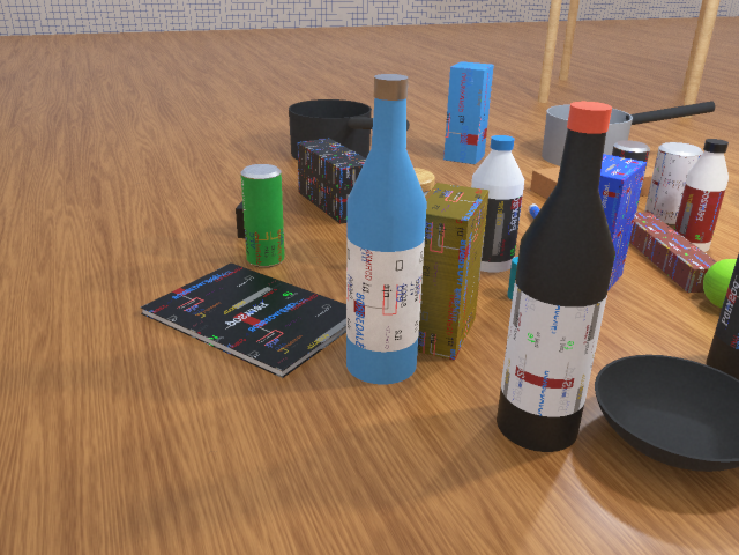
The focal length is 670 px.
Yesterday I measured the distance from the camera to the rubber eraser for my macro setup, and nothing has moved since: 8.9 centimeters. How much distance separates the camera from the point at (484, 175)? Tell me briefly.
I'd estimate 87.8 centimeters.
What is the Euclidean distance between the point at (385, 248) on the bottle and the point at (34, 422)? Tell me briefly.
Straight line: 36.6 centimeters.
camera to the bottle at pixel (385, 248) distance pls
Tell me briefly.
61.7 centimeters.
